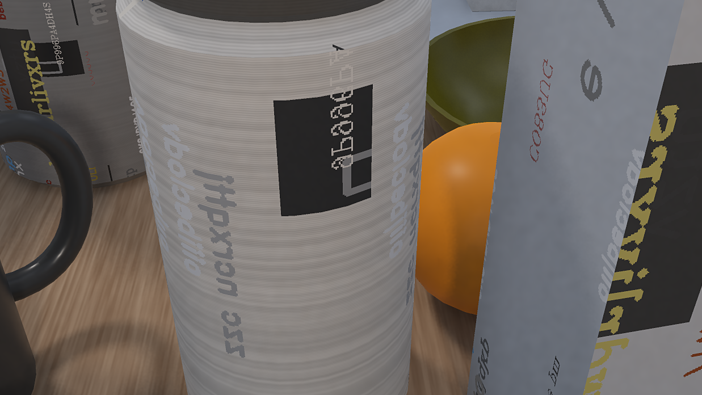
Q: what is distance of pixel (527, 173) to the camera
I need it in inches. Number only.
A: 6.8
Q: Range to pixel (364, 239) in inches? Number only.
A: 7
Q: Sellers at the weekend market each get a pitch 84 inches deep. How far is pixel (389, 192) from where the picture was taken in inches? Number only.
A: 6.9
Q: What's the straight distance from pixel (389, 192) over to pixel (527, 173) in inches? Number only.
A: 1.2
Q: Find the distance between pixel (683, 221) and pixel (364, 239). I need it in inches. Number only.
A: 2.8
